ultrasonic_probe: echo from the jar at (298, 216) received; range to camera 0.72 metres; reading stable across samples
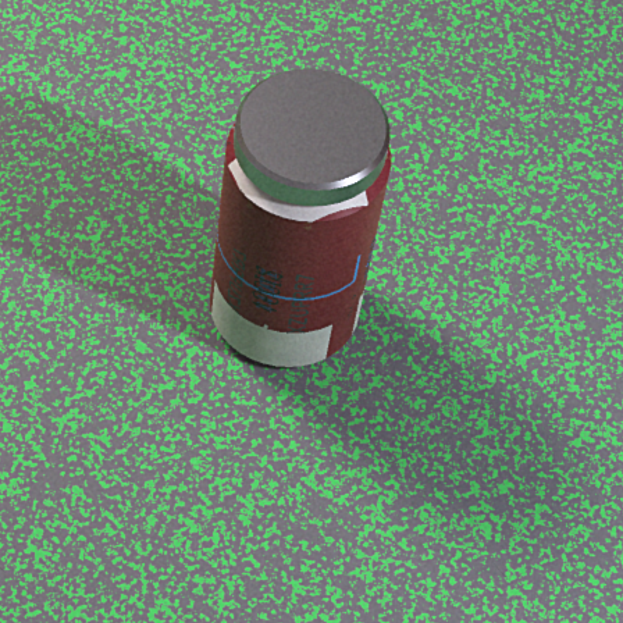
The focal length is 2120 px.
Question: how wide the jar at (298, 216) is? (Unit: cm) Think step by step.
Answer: Depth = 72.0 cm (your figure)
Opposite edges: (220, 201), (376, 233)
Size in pixels = √((376 − 220)² + (233 − 201)²) = 159 px
Physical size = depth × size in pixels / focal length = 72.0 × 159 / 2120 = 5.4 cm
